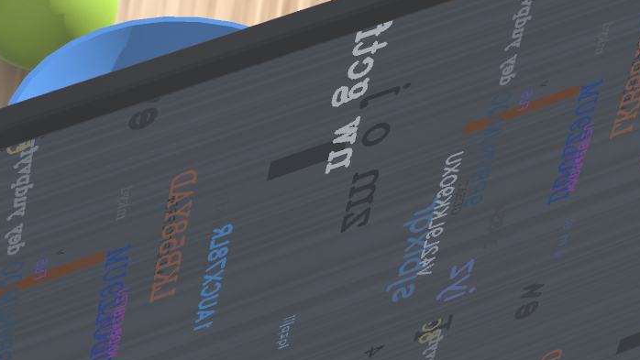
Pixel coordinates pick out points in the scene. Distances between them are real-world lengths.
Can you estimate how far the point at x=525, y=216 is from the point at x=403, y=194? 6.7 centimetres
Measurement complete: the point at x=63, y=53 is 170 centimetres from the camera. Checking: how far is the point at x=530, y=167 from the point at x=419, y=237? 4.4 centimetres
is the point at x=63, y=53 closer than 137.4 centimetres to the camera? no
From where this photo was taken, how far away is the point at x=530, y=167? 128.1 centimetres
